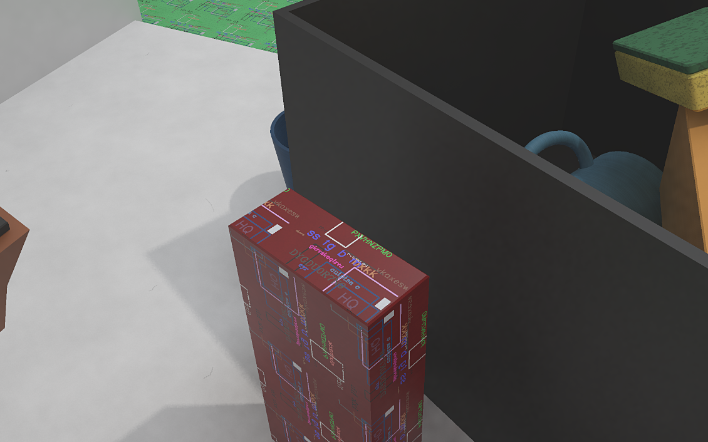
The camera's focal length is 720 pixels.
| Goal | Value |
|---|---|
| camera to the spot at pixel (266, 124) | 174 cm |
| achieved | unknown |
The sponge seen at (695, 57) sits 40 cm from the camera.
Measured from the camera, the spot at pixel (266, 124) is 72 cm away.
